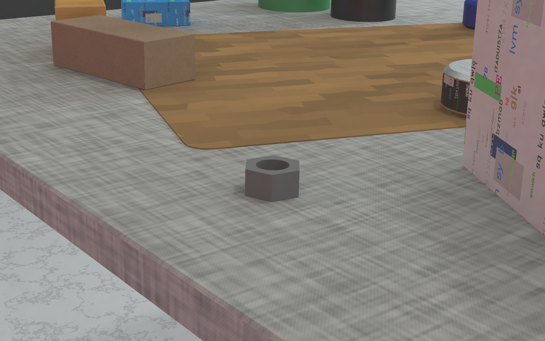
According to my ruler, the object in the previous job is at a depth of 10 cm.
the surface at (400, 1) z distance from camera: 131 cm
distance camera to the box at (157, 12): 105 cm
